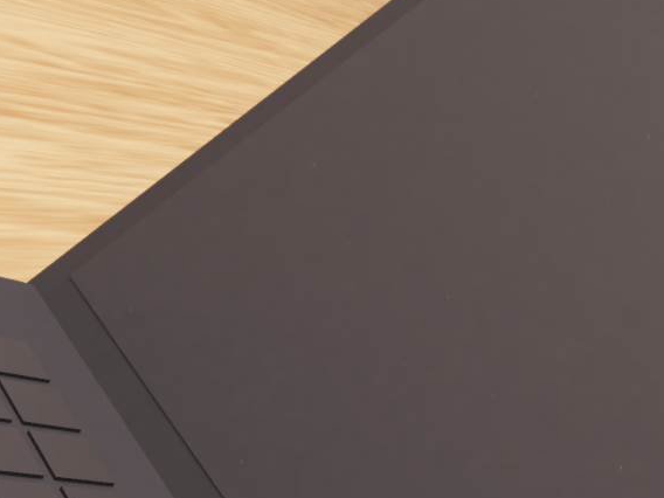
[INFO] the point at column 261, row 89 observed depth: 82.7 cm
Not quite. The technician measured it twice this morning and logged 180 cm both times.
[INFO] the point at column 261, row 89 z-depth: 180 cm
